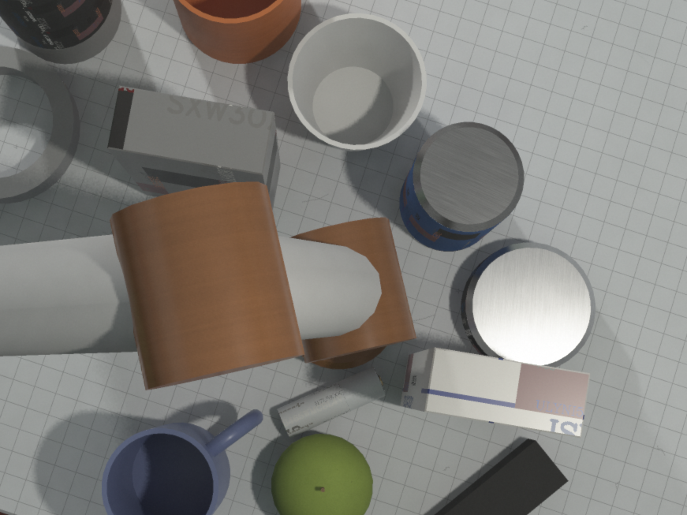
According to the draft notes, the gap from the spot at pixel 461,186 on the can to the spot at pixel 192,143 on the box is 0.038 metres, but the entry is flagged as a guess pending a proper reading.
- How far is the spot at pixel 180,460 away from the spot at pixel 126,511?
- roughly 0.076 metres
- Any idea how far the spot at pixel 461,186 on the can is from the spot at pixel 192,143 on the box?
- roughly 0.164 metres
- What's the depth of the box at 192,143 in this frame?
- roughly 0.705 metres
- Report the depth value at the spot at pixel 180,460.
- roughly 0.859 metres
